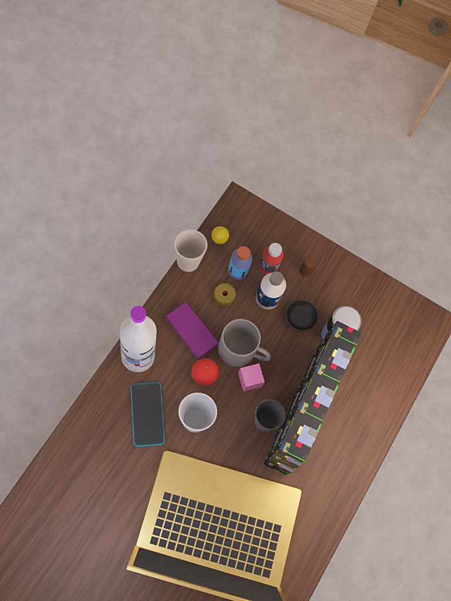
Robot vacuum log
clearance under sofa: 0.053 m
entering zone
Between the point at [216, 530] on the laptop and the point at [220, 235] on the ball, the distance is 0.68 m.
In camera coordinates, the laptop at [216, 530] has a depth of 1.66 m.
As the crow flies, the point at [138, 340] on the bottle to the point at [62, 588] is 0.54 m.
